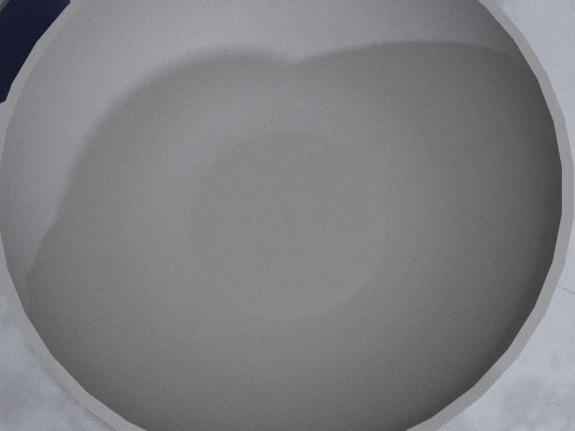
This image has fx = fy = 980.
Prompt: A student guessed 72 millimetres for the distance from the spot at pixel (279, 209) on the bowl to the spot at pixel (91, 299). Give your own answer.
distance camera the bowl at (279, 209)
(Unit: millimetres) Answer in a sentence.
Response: The camera is 292 millimetres from the bowl at (279, 209).

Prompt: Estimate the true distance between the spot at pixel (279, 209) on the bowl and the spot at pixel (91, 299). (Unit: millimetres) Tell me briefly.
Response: Approximately 61 millimetres.

